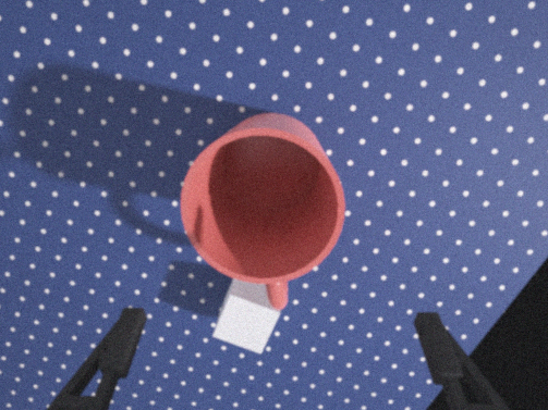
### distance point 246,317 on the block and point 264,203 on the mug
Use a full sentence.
As the crow flies, point 246,317 on the block to point 264,203 on the mug is 82 millimetres.

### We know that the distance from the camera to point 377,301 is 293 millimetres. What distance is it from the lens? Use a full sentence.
The z-distance from the camera to point 377,301 is 293 millimetres.

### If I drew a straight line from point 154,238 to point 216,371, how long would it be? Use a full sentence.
Taking depth into account, point 154,238 and point 216,371 are 132 millimetres apart.

